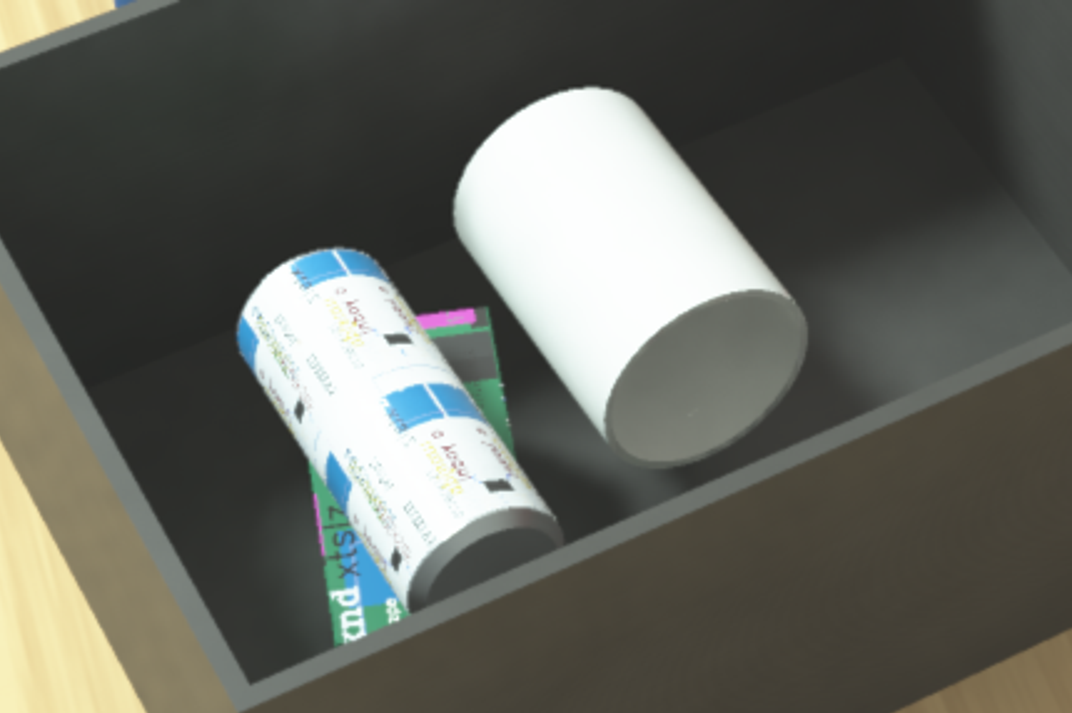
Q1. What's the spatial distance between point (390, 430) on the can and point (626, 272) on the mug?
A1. approximately 10.7 cm

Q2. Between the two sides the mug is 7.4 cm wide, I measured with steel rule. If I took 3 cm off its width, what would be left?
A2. 4.4 cm

